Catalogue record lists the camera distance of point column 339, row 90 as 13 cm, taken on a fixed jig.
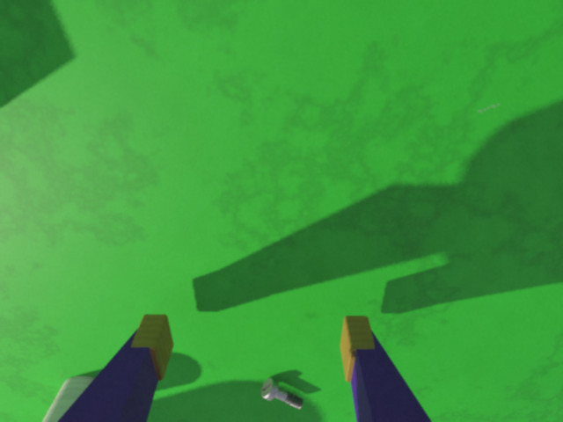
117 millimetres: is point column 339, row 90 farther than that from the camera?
Yep.
